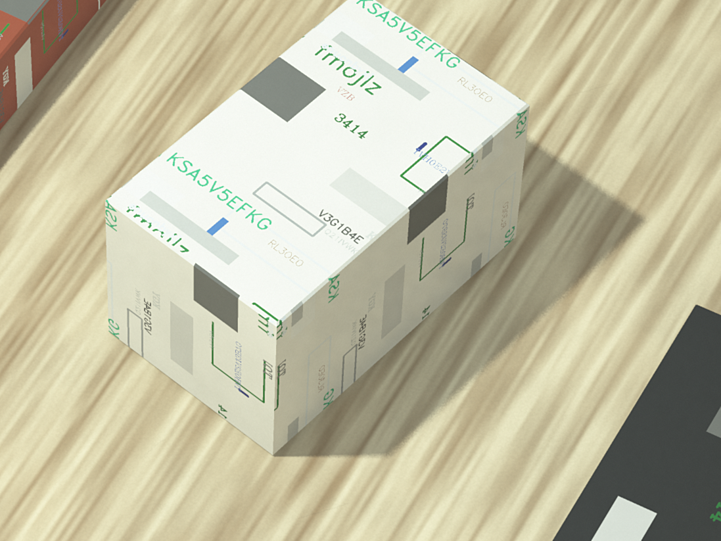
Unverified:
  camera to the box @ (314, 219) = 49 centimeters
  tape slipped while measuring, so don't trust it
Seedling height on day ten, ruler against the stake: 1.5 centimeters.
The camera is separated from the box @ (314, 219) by 118 centimeters.
